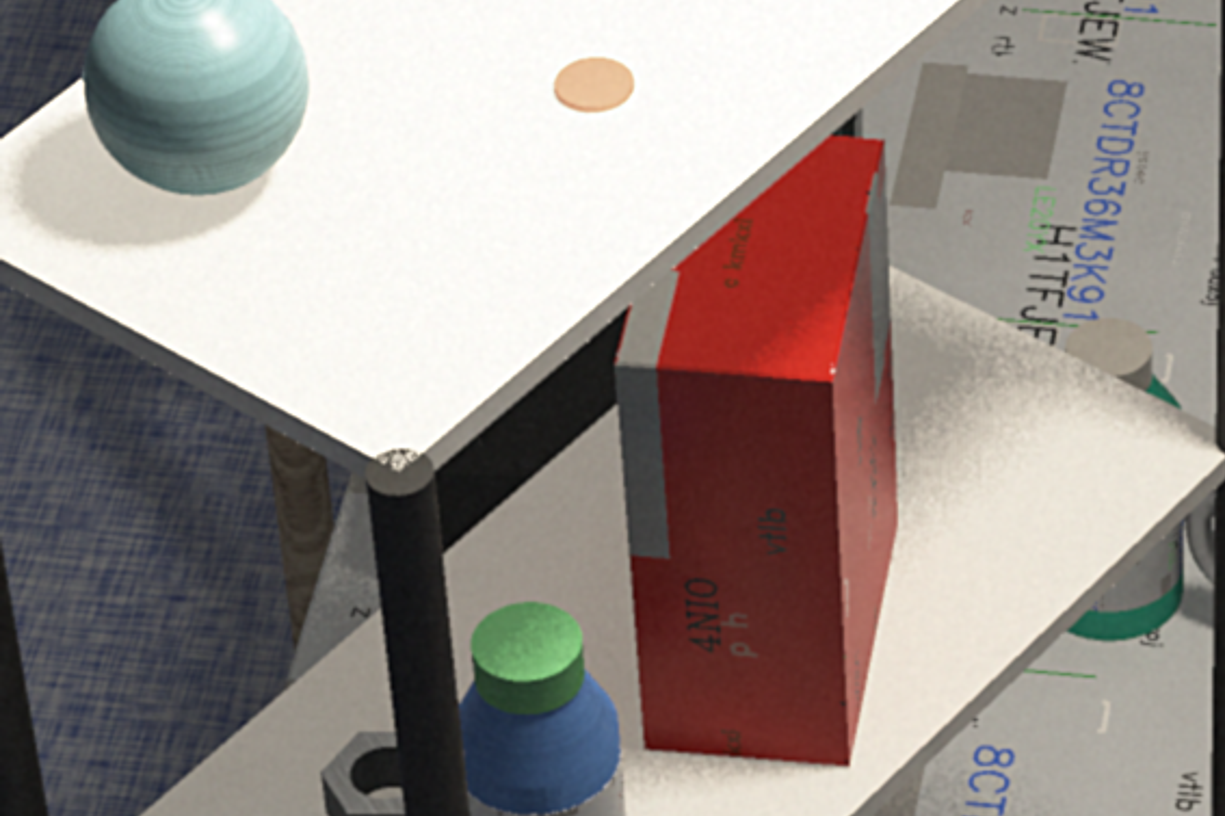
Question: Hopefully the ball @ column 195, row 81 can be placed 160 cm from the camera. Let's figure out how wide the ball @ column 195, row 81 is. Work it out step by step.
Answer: Depth ≈ 156.1 cm
Endpoints: (116, 2), (276, 161)
Size in pixels = sqrt((276 - 116)^2 + (161 - 2)^2) = 226 px
Focal length ≈ 6270 px
True size = depth * size in pixels / focal length = 156.1 * 226 / 6270 = 5.6 cm
